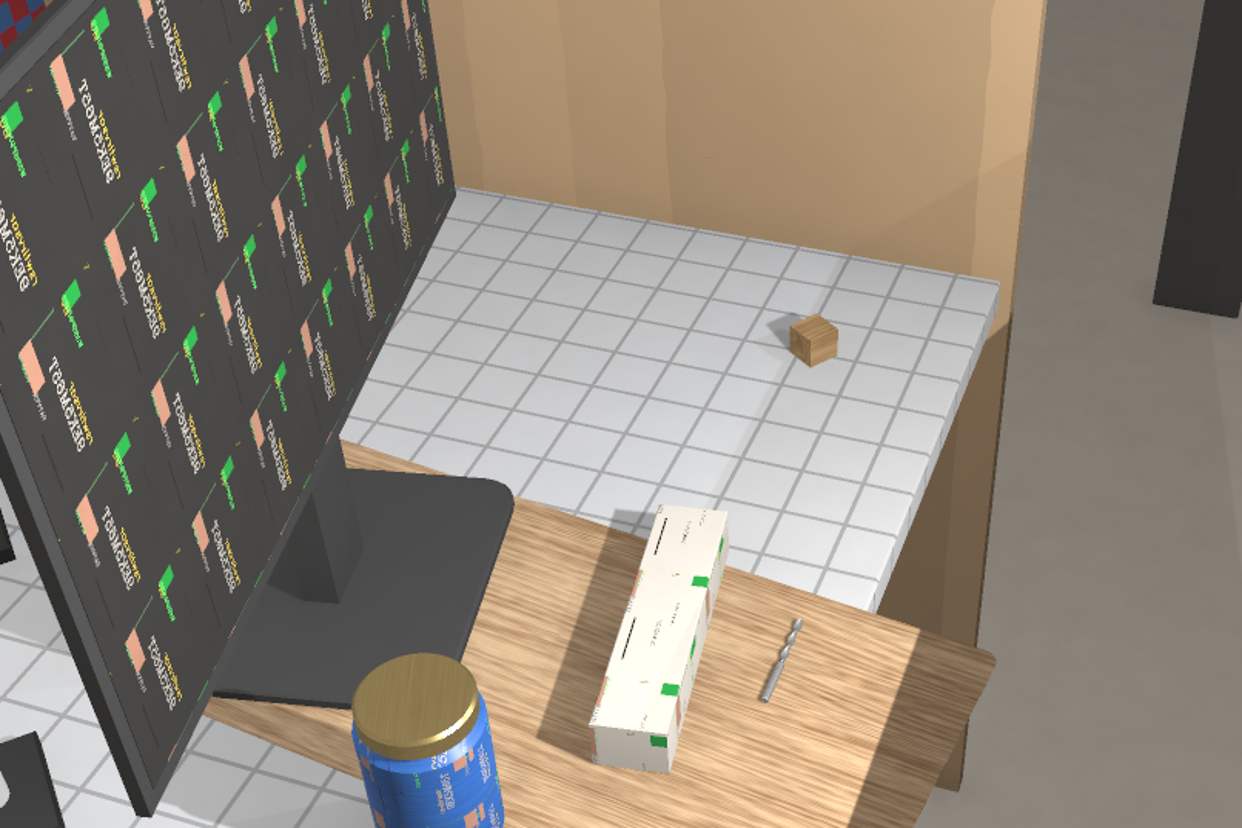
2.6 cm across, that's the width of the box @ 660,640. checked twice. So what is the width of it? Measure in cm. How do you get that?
Actual size = 2.6 cm (as stated)
No estimate is needed, so the answer is 2.6 cm.
